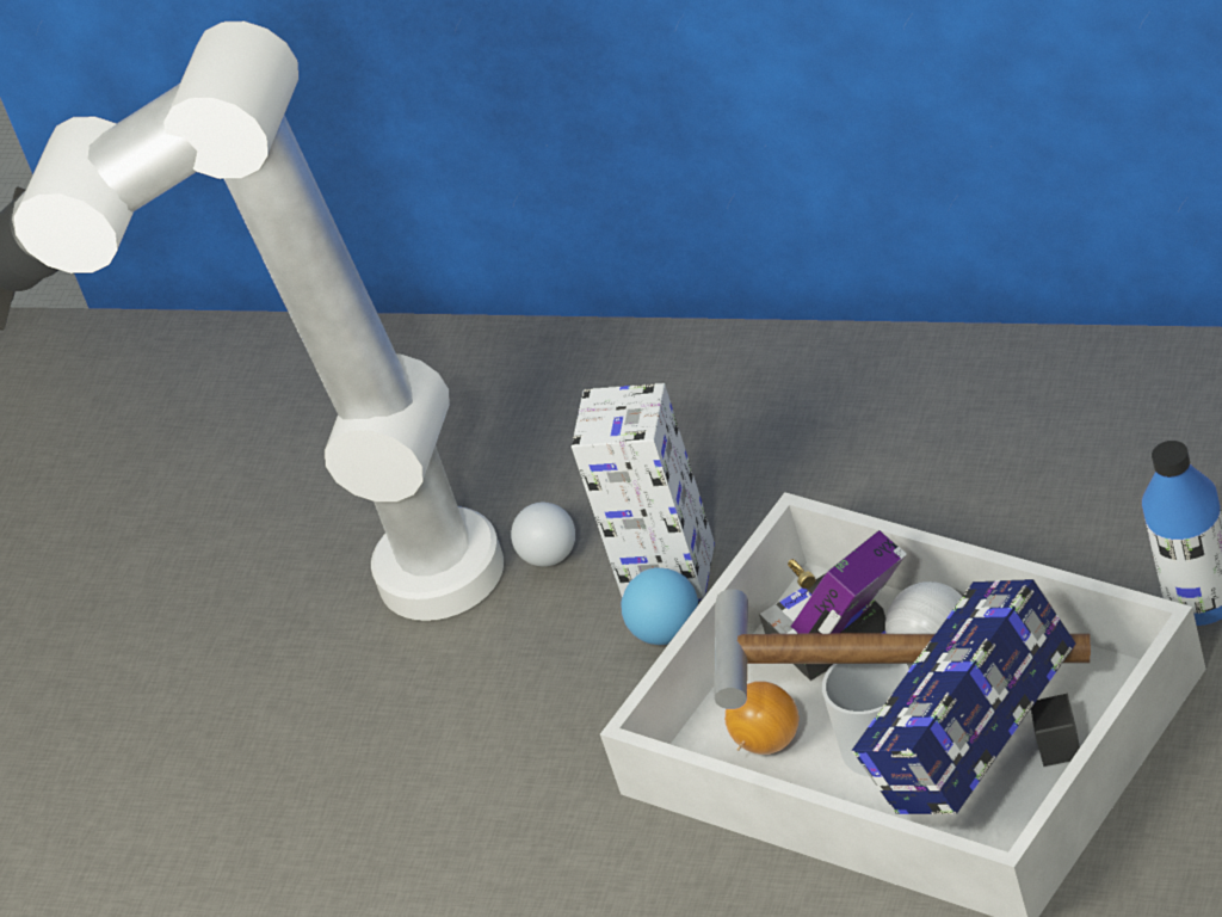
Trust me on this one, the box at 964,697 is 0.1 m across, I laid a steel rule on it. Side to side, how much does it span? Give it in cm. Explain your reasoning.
True size = 10.0 cm (given)
Answer: 10.0 cm
